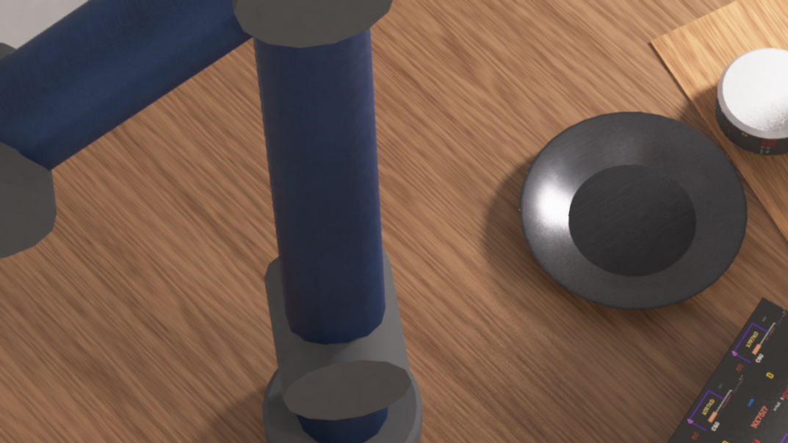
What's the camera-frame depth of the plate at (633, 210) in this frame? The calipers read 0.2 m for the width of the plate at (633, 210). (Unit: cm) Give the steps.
True size = 20.0 cm (from the question)
Edges: (519, 210), (746, 210)
Size in the image = 746 − 519 = 227 px
Focal length ≈ 2980 px
Depth = focal length × true size ÷ size in the image = 2980 × 20.0 ÷ 227 = 262.6 cm
